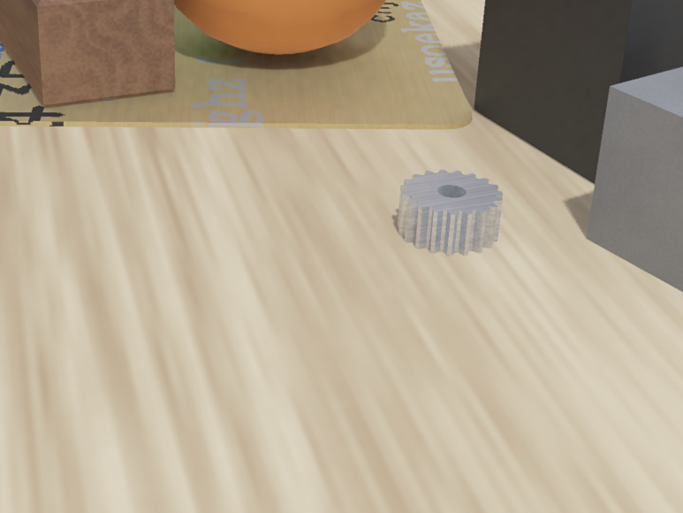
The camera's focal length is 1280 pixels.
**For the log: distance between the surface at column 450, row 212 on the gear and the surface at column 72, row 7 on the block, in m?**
0.129 m.

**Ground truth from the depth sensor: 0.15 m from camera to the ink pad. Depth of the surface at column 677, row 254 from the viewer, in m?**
0.29 m.

